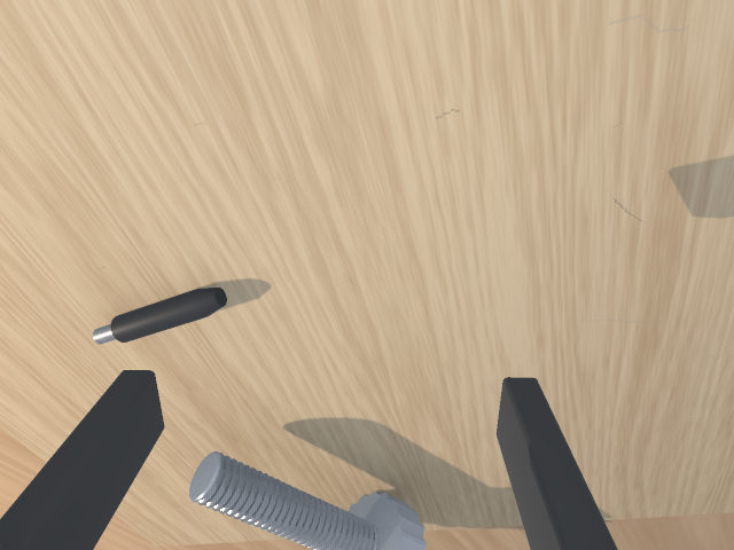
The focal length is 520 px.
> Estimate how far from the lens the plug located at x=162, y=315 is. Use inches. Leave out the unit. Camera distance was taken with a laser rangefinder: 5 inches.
5
